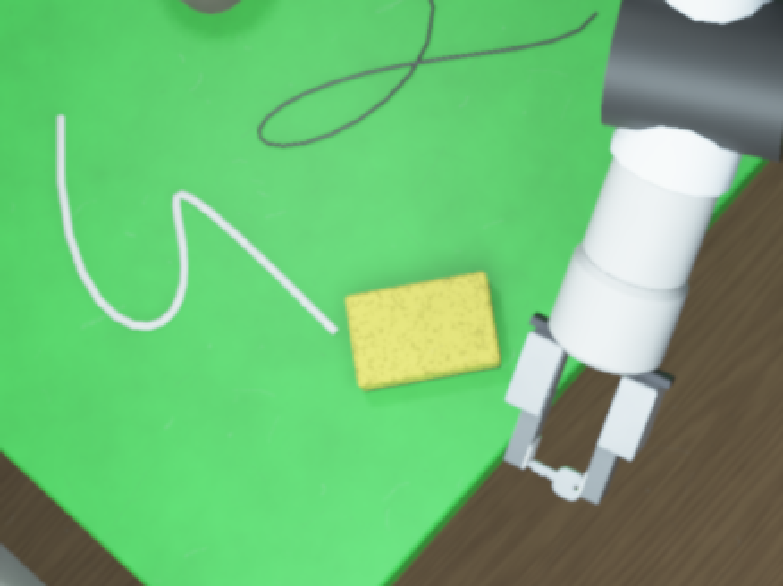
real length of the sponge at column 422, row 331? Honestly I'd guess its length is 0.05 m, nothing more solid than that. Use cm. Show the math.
Distance from the camera ~ 250.6 cm
Endpoints: (353, 344), (493, 319)
Apparent size = sqrt((493 - 353)**2 + (344 - 319)**2) = 142 px
Focal length ~ 3740 px
Real size = distance from the camera * apparent size / focal length = 250.6 * 142 / 3740 = 9.5 cm
